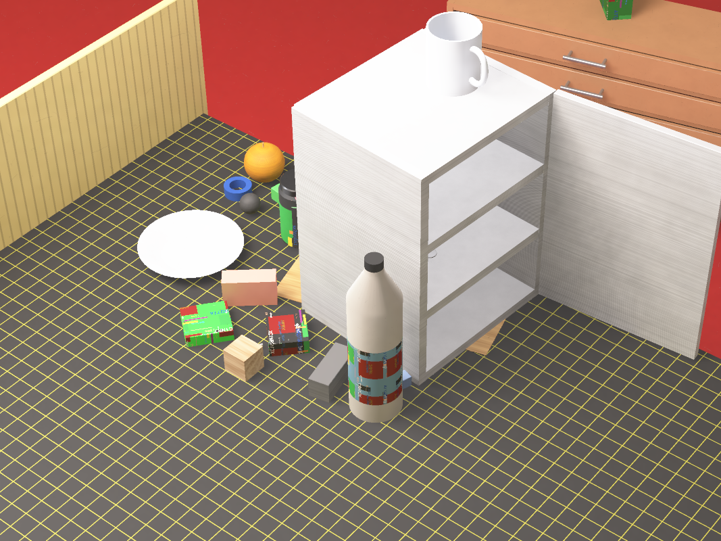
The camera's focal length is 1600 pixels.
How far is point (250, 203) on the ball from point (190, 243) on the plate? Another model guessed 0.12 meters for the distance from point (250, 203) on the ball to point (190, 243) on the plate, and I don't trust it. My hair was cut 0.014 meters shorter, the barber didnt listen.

0.14 meters

